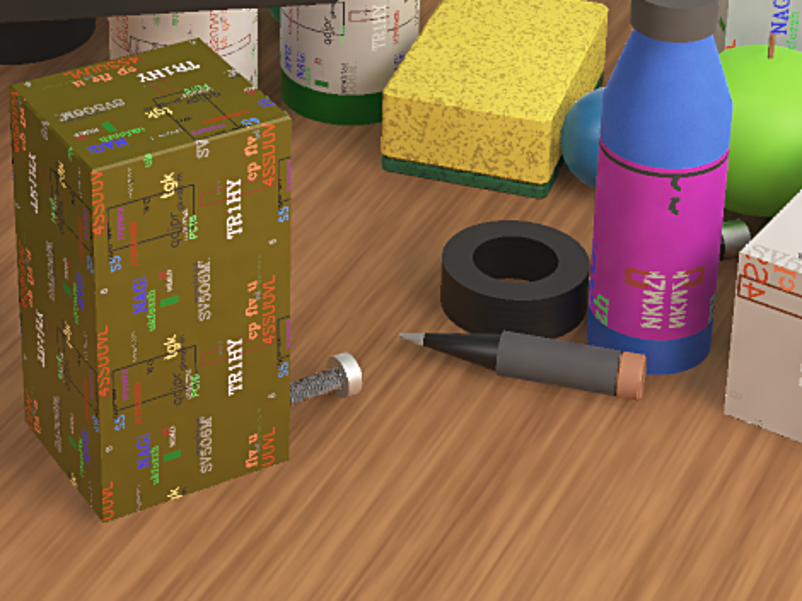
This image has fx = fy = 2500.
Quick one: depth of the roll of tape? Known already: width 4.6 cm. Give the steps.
True span = 4.6 cm (from the question)
Endpoints: (442, 272), (587, 283)
Span in the image = sqrt((587 - 442)**2 + (283 - 272)**2) = 145 px
Depth = focal length * true span / span in the image = 2500 * 4.6 / 145 = 79.3 cm
